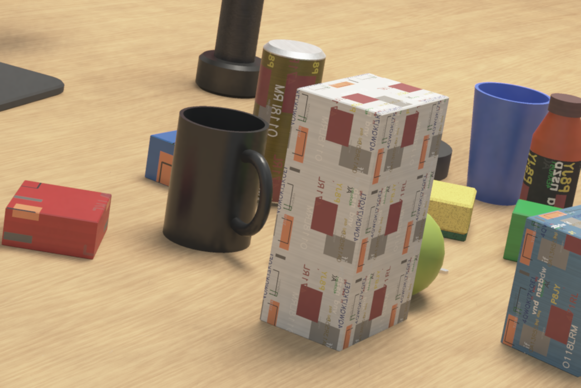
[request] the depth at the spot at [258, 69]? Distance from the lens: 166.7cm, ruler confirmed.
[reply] 166.7cm
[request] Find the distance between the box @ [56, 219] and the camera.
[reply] 115.7cm
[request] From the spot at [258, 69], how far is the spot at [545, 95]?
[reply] 33.4cm
